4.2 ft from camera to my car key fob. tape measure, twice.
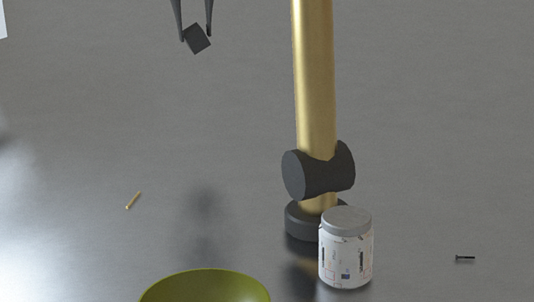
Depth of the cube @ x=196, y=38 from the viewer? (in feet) 5.7
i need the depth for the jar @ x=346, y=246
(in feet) 3.9
